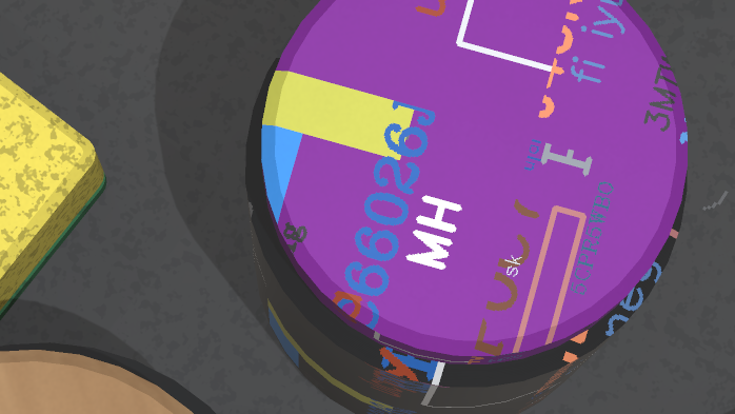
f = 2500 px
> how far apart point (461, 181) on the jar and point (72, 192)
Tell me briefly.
About 107 mm.
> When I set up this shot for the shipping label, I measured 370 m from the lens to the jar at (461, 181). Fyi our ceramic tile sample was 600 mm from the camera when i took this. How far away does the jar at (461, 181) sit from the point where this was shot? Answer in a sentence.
370 m can't be right. It looks like about 366 mm.
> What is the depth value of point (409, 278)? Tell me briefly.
363 mm, roughly.
